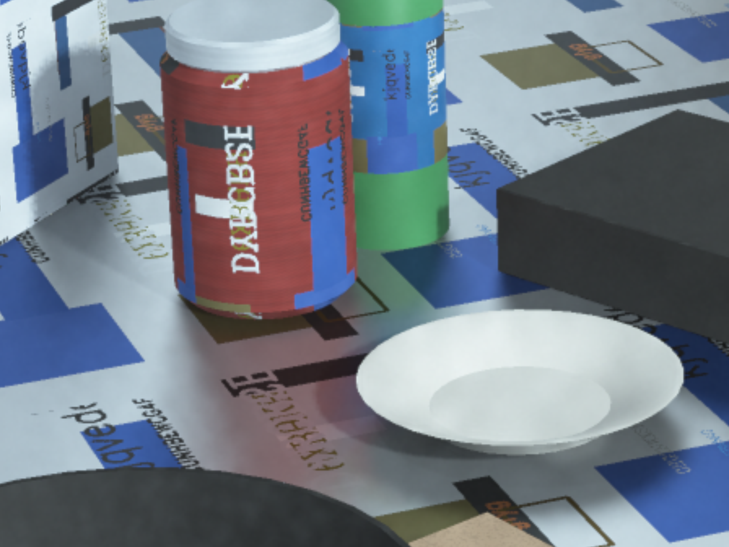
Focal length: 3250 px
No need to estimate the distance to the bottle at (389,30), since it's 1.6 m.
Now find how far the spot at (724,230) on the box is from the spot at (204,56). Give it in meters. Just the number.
0.26
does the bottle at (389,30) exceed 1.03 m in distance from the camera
Yes
